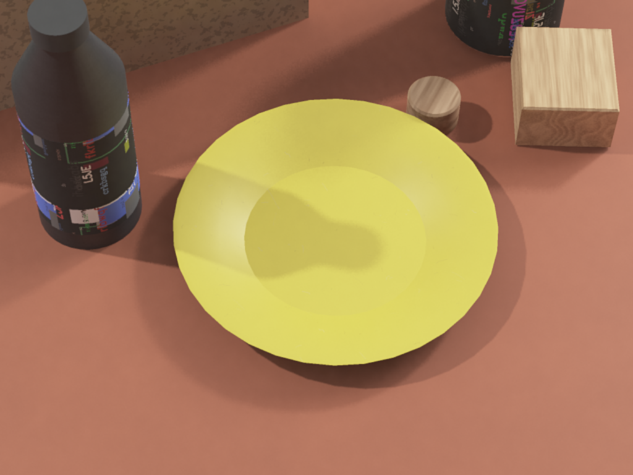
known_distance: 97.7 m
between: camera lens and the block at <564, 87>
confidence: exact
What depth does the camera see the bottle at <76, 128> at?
86 cm.
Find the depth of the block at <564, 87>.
It looks closer to 97.7 cm, so I'd double-check that 97.7 m.
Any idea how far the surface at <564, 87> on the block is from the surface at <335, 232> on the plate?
16.2 cm.
